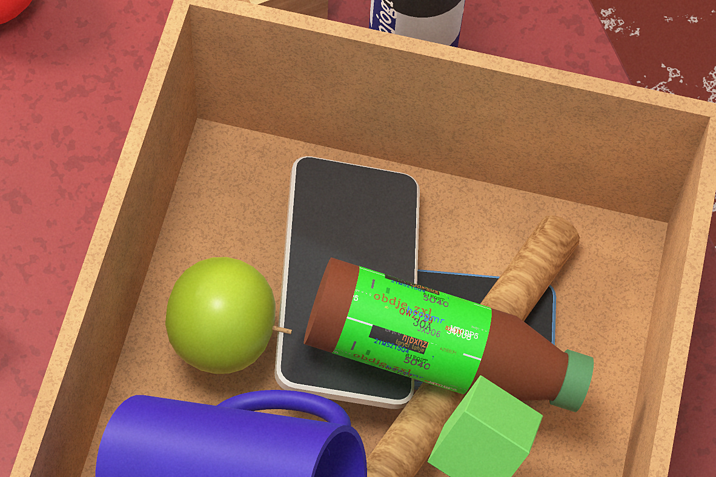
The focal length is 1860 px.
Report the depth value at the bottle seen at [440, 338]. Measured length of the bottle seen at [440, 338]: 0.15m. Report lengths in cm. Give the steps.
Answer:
Actual size = 15.0 cm (from the question)
Edges: (315, 299), (589, 386)
Size in the image = sqrt((589 - 315)**2 + (386 - 299)**2) = 287 px
Distance = focal length * actual size / size in the image = 1860 * 15.0 / 287 = 97.2 cm
